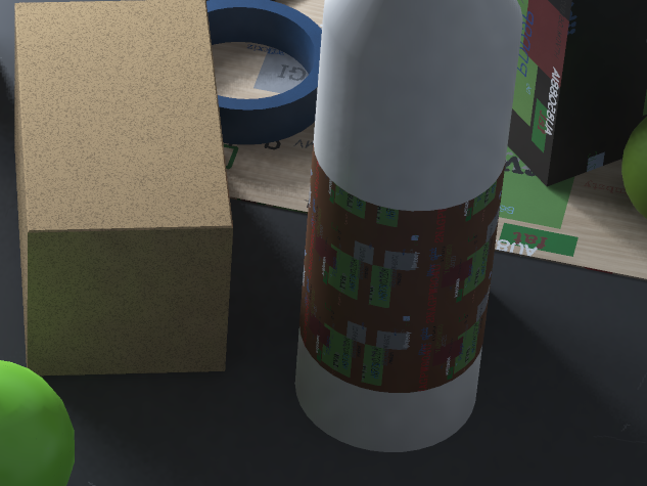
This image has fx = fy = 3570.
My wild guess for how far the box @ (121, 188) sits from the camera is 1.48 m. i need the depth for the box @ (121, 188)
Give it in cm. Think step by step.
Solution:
Real size ≈ 19.3 cm
Edges: (119, 1), (128, 372)
Apparent size = √((128 - 119)² + (372 - 1)²) = 371 px
Depth = focal length × real size / apparent size = 3570 × 19.3 / 371 = 185.7 cm
